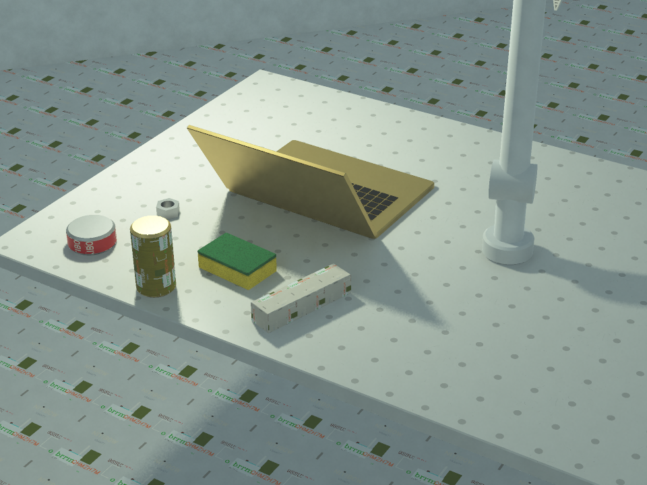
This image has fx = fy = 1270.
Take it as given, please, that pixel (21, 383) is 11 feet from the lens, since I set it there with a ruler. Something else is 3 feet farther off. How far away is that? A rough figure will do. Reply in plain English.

Going by the figure you gave, it's 14 feet.

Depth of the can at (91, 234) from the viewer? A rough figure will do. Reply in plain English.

The scene depth at the can at (91, 234) is 7 feet.

